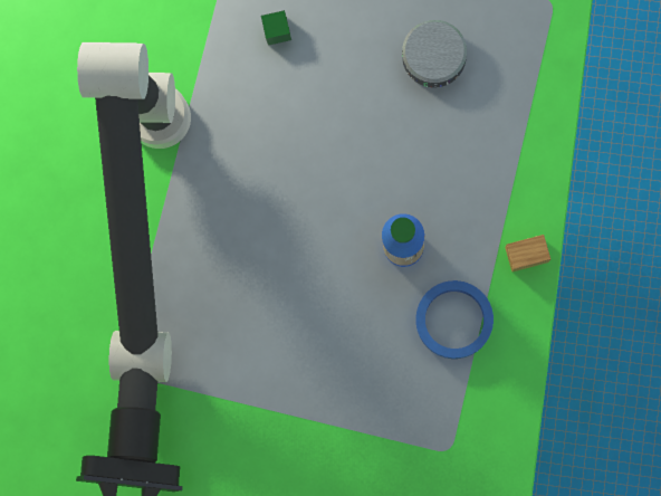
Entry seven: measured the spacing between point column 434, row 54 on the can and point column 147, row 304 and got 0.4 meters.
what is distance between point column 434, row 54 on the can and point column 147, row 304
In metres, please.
0.4 meters
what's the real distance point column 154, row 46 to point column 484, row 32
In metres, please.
~0.36 meters
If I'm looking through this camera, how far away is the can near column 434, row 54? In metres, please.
~1.55 meters
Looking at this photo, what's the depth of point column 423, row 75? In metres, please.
~1.55 meters
